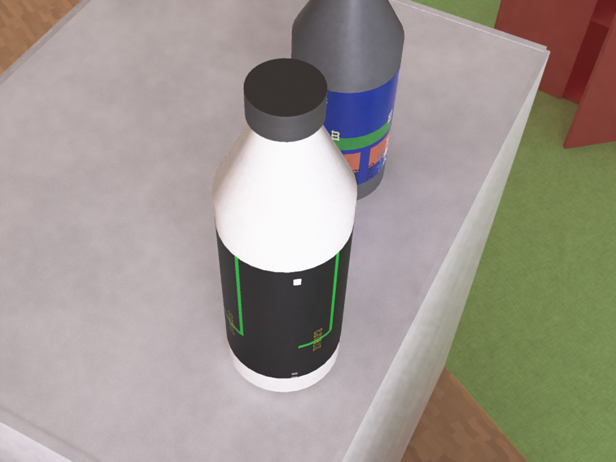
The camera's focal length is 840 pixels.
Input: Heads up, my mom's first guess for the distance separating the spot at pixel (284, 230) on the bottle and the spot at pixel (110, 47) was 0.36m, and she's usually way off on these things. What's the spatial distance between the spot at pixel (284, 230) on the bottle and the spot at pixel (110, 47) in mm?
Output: 315
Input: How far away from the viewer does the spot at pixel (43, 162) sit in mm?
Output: 517
